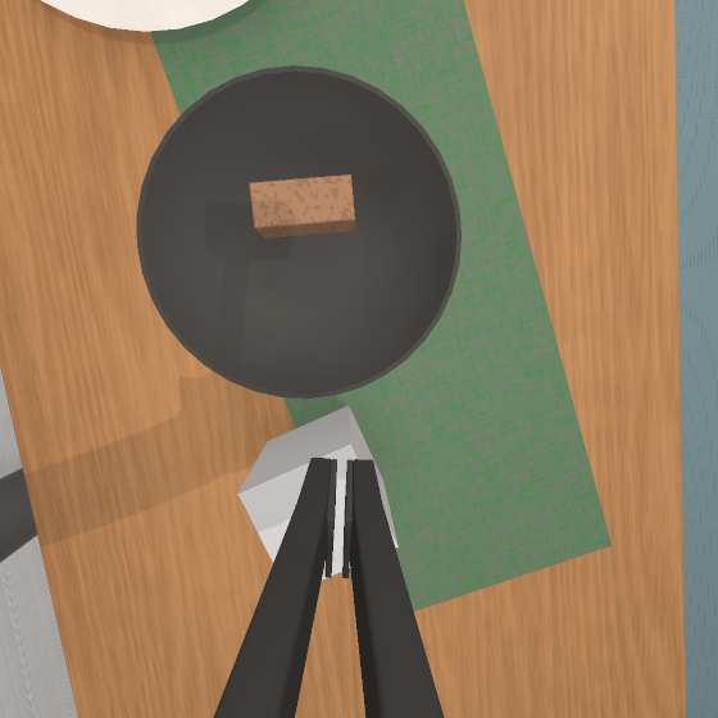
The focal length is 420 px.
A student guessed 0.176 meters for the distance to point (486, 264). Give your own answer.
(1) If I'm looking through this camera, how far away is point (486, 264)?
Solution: Somewhere near 0.315 meters.
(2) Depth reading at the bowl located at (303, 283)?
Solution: It's 0.308 meters away.
